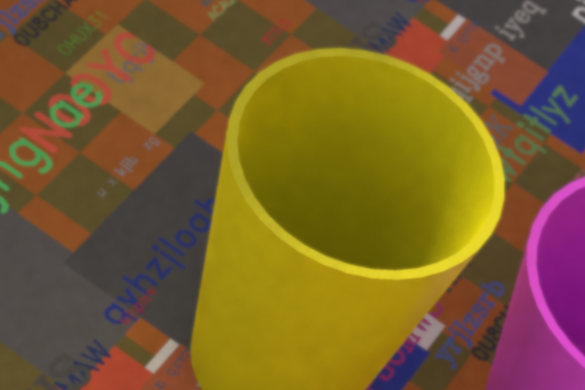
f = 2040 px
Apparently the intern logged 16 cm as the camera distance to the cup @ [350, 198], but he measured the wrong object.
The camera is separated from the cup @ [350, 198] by 63.5 cm.
